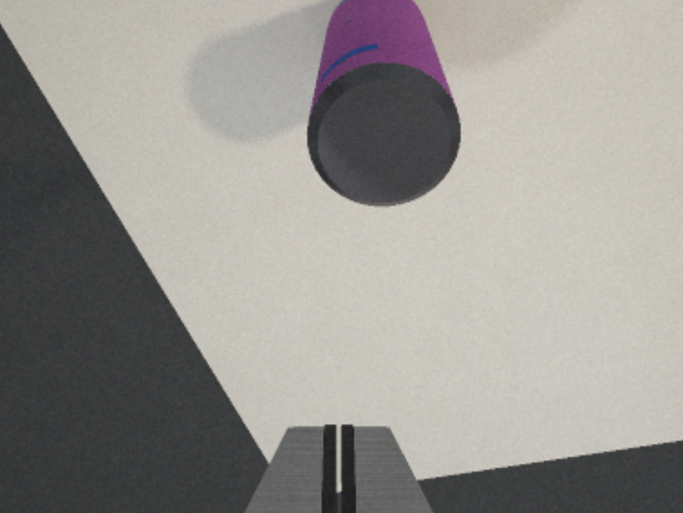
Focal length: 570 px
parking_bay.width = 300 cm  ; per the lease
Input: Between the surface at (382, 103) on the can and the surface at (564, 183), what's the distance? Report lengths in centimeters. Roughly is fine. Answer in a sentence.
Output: That's roughly 20 cm.
